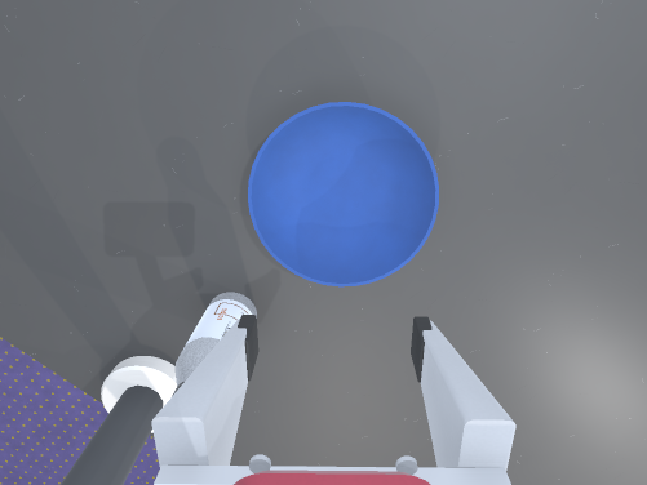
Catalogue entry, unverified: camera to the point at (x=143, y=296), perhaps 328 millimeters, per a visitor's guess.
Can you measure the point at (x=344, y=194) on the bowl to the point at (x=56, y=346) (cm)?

Estimated: 34.9 centimeters.

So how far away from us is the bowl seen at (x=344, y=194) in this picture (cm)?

Its depth is about 38.3 centimeters.

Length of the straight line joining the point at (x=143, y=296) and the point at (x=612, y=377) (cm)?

They're about 50.1 centimeters apart.

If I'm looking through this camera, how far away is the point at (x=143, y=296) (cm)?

I'd say 43.6 centimeters.

